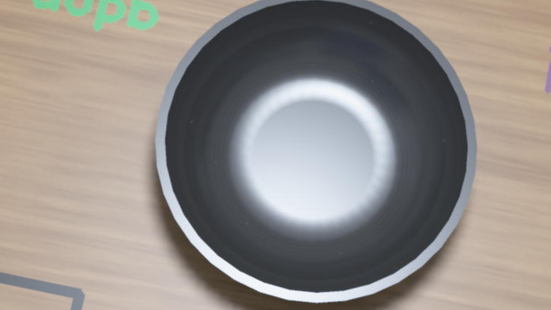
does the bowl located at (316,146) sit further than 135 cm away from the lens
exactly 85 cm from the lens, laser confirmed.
Nope.

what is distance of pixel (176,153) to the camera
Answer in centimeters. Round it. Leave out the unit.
83

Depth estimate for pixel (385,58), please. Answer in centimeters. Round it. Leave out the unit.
85

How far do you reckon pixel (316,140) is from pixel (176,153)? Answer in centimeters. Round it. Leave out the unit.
7

